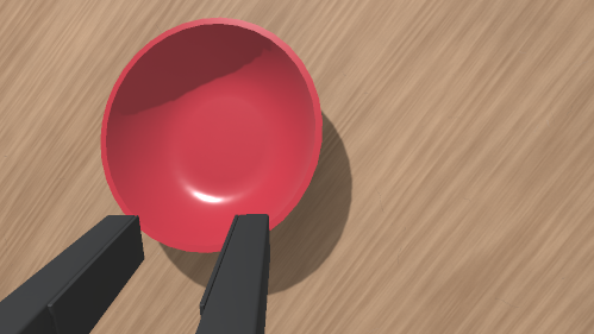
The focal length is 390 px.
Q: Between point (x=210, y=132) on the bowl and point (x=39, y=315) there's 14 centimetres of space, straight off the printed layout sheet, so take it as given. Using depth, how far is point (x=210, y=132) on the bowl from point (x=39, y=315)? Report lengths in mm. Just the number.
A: 140
